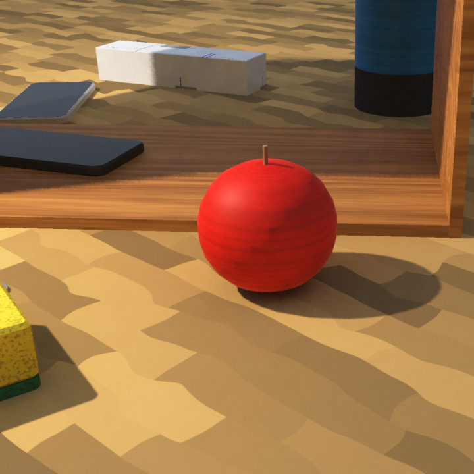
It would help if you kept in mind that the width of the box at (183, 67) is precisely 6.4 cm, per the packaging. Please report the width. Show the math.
Real size ≈ 6.4 cm, as given
There's nothing to calculate: the width is 6.4 cm.
